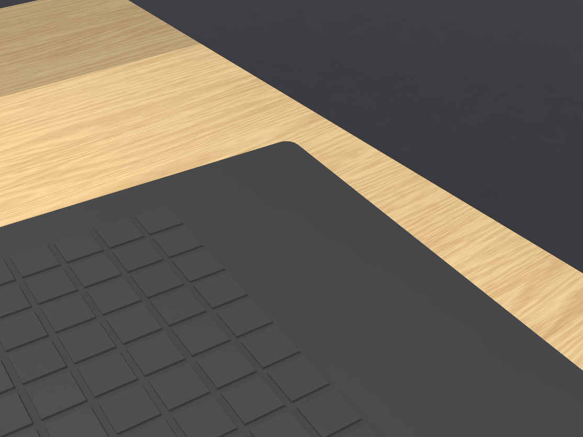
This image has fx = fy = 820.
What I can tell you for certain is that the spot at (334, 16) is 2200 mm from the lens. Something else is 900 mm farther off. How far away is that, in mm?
3100 mm
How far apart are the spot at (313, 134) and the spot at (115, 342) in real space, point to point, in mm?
199 mm
